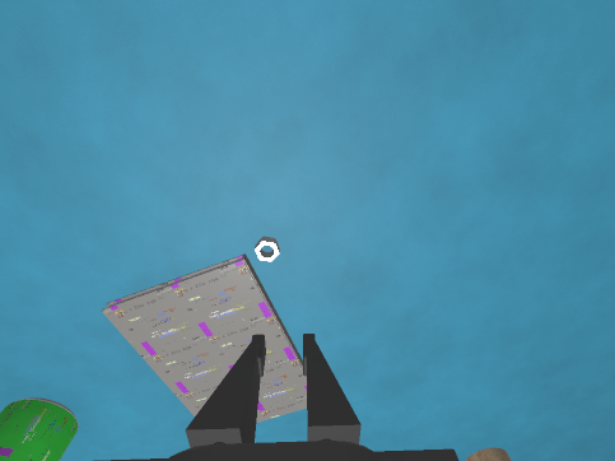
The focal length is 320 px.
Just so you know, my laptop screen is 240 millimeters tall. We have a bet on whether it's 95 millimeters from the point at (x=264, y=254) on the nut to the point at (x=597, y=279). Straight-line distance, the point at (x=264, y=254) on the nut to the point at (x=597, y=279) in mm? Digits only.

287

